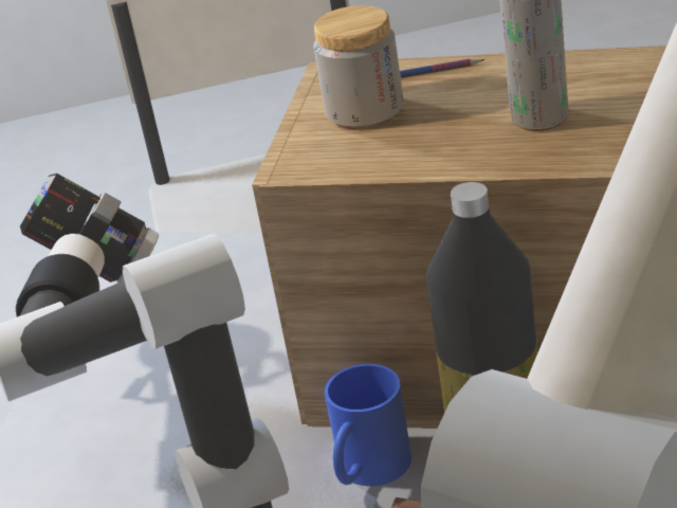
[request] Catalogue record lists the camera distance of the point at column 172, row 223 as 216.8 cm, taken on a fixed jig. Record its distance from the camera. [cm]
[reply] 216.8 cm.
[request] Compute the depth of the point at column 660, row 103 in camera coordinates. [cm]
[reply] About 63.2 cm.
